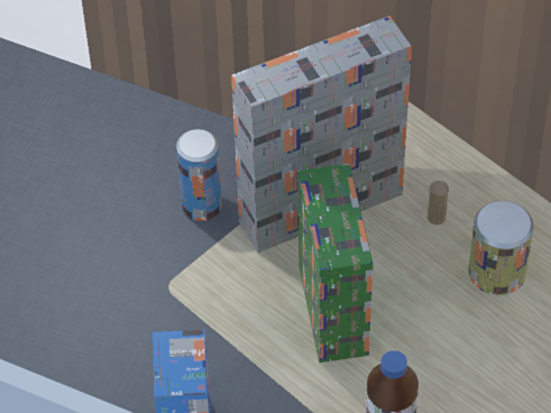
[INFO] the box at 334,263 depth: 220 centimeters
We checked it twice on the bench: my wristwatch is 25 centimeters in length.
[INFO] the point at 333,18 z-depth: 280 centimeters
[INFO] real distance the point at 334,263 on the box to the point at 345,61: 25 centimeters
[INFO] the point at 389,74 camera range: 230 centimeters
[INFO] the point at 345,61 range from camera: 227 centimeters
